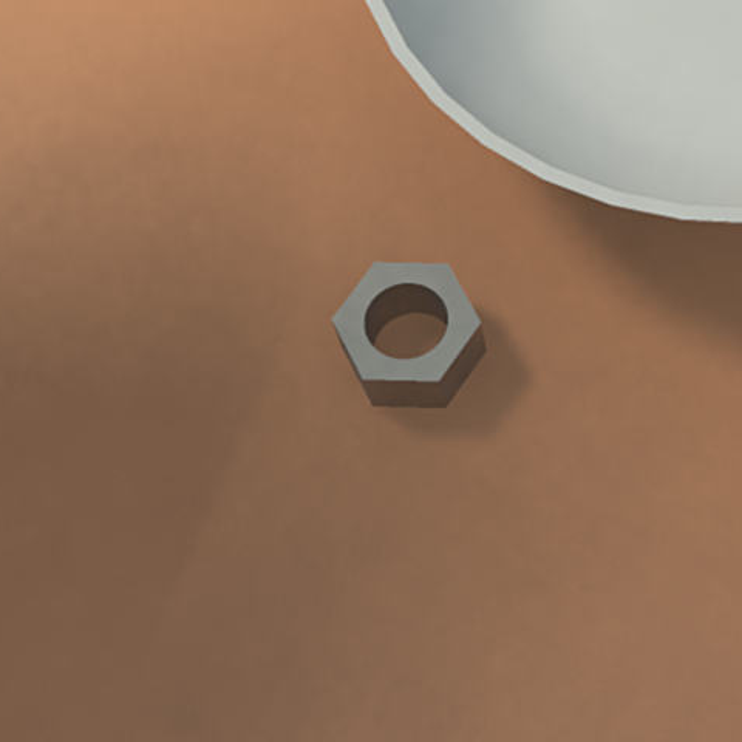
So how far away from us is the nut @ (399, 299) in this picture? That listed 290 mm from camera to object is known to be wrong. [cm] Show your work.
Physical size ≈ 2.6 cm
Edge pixels: (351, 364), (470, 305)
Apparent size = √((470 − 351)² + (364 − 305)²) = 133 px
Focal length ≈ 1900 px
Distance = focal length × physical size / apparent size = 1900 × 2.6 / 133 = 37.1 cm
